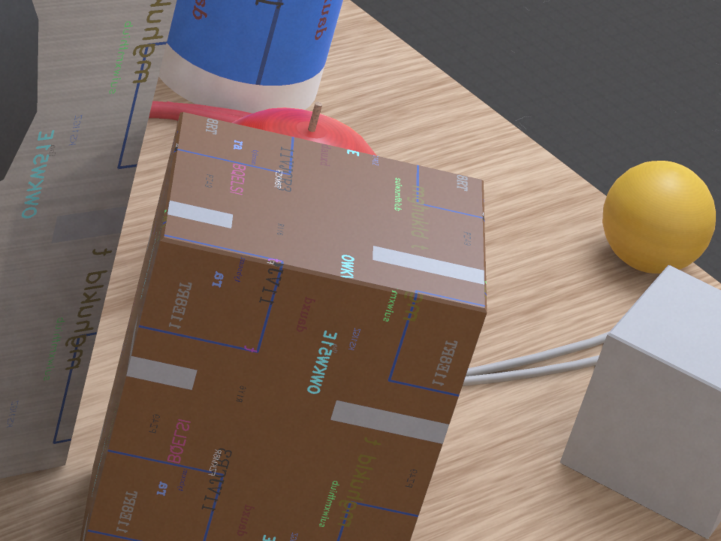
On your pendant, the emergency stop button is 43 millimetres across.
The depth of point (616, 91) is 2562 millimetres.
